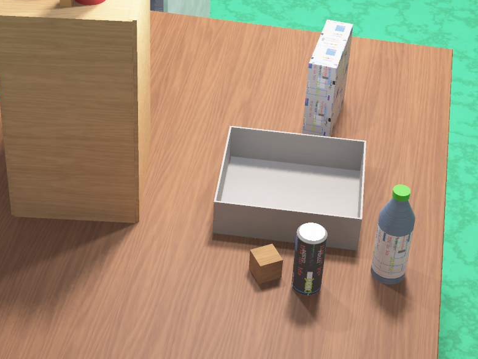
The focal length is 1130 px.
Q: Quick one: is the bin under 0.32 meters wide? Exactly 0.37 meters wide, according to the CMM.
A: No.
